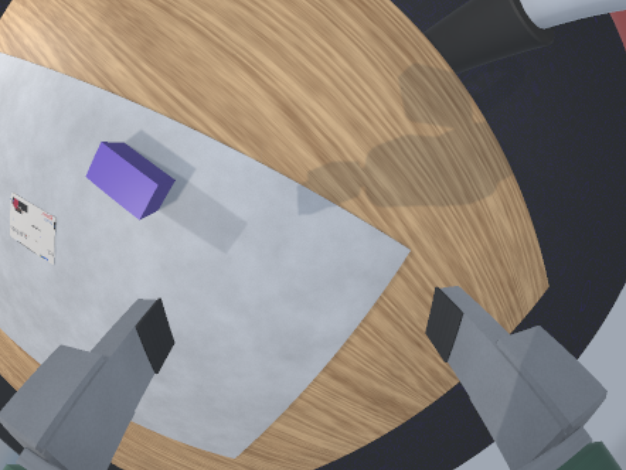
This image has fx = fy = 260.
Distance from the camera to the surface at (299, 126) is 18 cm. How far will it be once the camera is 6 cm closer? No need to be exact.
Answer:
12 cm.
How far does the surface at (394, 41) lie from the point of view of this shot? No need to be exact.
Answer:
Roughly 17 cm.
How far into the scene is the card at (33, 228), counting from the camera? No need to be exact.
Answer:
Roughly 16 cm.
